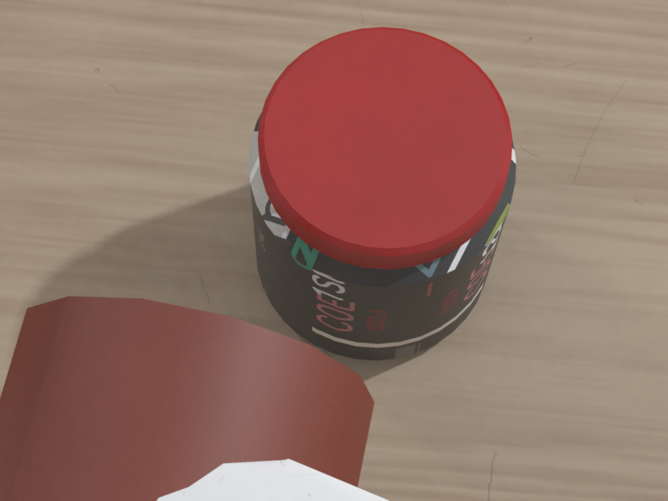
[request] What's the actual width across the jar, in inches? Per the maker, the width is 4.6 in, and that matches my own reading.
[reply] 4.6 in
